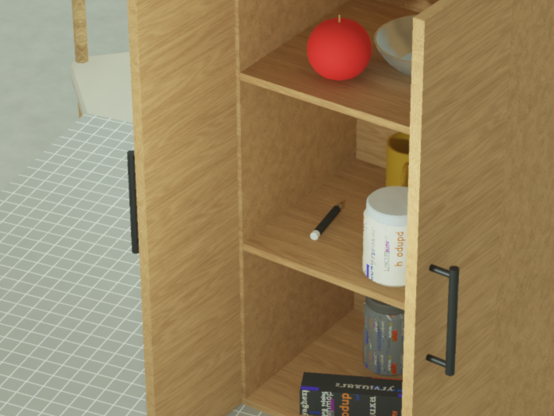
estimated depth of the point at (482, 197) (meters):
2.42
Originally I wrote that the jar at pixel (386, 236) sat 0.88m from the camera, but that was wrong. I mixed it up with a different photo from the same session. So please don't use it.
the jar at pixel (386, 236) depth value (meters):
2.62
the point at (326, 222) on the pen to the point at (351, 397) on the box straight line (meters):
0.24
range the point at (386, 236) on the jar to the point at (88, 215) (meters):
0.81
